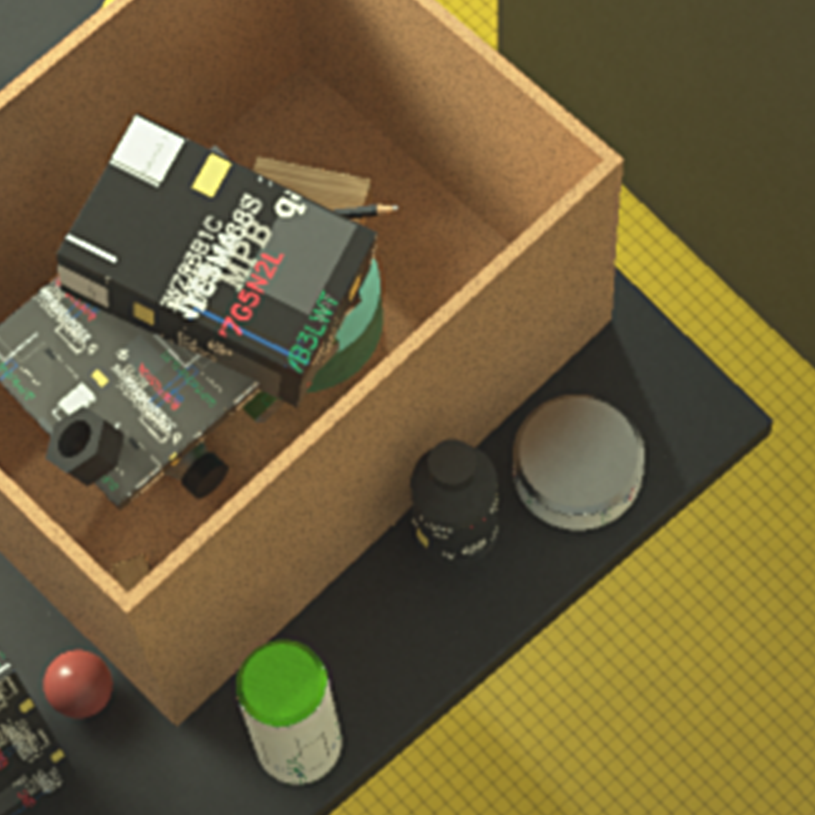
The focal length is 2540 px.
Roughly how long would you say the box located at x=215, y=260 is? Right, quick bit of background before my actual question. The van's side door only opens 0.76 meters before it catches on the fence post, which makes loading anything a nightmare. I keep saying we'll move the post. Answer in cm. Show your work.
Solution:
Distance from the camera ~ 149.3 cm
Opposite edges: (88, 197), (340, 323)
Size in the image = sqrt((340 - 88)**2 + (323 - 197)**2) = 282 px
Physical size = distance from the camera * size in the image / focal length = 149.3 * 282 / 2540 = 16.6 cm
